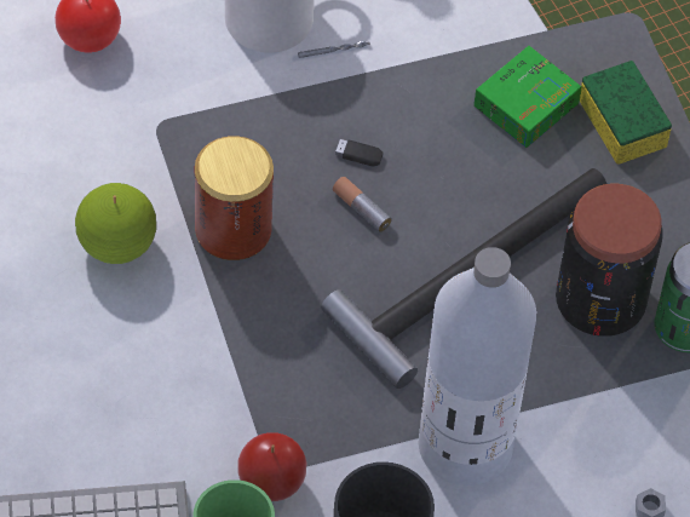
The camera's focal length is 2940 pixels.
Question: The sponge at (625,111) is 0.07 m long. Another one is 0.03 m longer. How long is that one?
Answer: That would be 0.1 m.

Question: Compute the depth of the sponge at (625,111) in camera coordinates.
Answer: The depth is 2.13 m.

